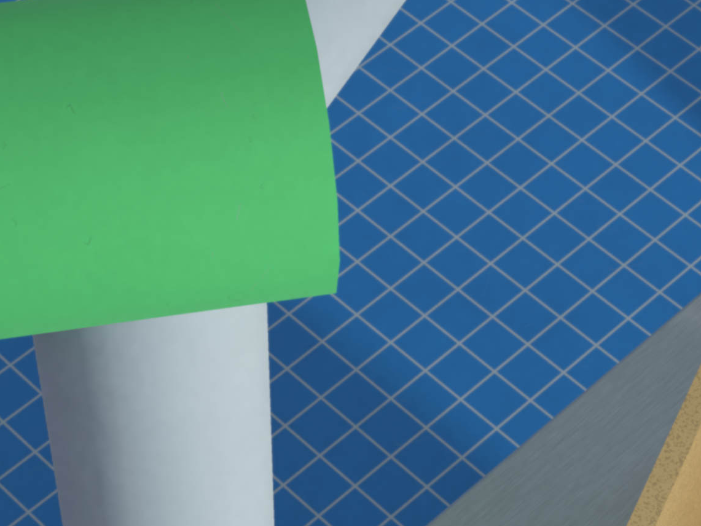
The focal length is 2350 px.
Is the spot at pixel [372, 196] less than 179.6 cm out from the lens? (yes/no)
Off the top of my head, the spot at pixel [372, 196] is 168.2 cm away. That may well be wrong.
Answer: no
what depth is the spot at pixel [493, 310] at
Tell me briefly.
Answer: Somewhere near 206.2 cm.
